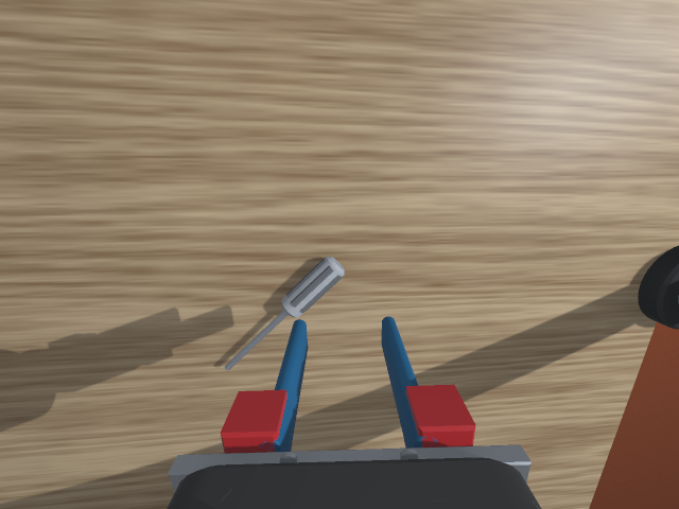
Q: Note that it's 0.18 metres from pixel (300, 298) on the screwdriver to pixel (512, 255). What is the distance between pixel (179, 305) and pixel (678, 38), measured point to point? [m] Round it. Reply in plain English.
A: Taking depth into account, pixel (179, 305) and pixel (678, 38) are 0.42 metres apart.
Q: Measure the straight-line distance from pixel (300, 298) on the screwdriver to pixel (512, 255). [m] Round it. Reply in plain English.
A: The Euclidean distance from pixel (300, 298) on the screwdriver to pixel (512, 255) measures 0.18 metres.
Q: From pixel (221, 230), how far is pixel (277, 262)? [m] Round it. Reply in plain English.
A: In the real scene, pixel (221, 230) and pixel (277, 262) are separated by 0.05 metres, point to point.
